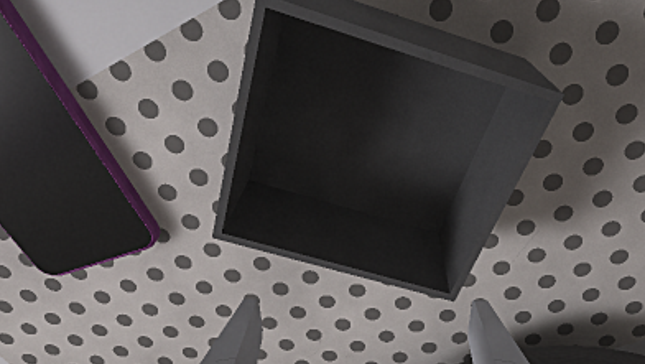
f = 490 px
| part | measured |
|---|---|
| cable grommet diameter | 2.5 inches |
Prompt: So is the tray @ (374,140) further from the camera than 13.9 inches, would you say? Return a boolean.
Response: False

